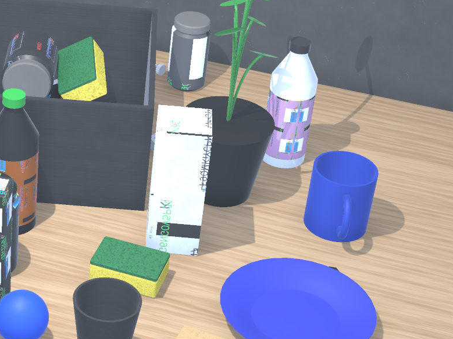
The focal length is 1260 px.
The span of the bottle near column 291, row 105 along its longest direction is 0.21m.
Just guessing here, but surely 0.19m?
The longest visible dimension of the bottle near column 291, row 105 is 0.21m.
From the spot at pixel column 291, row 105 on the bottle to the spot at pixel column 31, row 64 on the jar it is 0.38m.
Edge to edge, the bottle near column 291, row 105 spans 0.07m.
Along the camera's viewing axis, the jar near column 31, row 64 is 1.83m out.
